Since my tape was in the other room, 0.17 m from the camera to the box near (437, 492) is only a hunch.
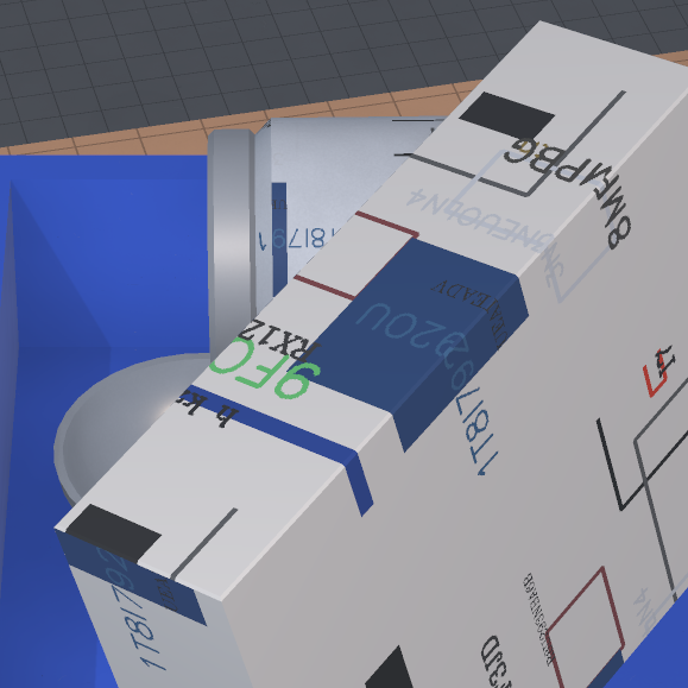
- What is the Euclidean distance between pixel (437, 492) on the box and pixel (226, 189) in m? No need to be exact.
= 0.19
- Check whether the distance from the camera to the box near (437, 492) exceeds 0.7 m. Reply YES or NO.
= YES
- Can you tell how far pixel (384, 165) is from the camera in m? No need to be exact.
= 1.26
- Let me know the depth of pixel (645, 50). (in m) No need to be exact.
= 2.93
